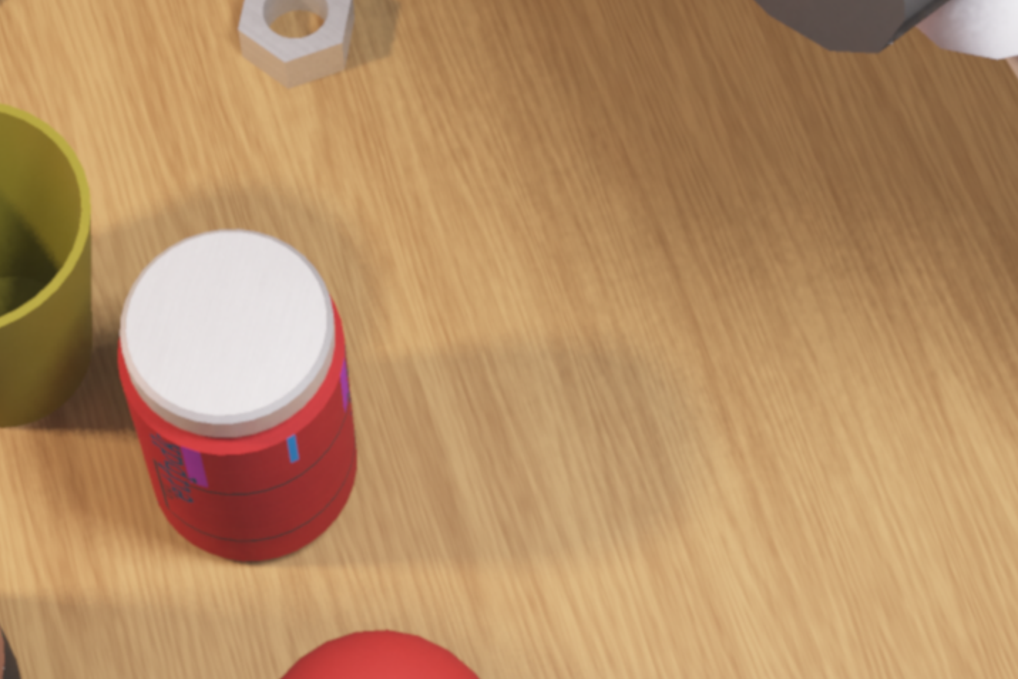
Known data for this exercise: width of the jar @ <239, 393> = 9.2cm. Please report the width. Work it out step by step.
Actual size = 9.2 cm, as given
Answer: 9.2 cm
